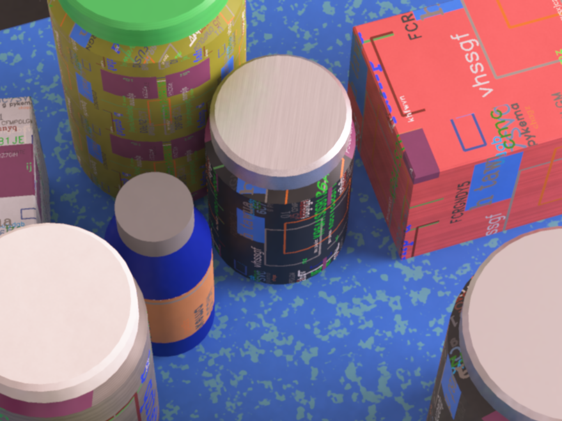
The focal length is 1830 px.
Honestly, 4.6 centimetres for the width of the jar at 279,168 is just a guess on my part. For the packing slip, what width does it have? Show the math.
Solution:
Depth: about 72.8 cm
Endpoints: (206, 169), (352, 169)
Size in pixels = 352 - 206 = 146 px
Real size = depth * size in pixels / focal length = 72.8 * 146 / 1830 = 5.8 cm
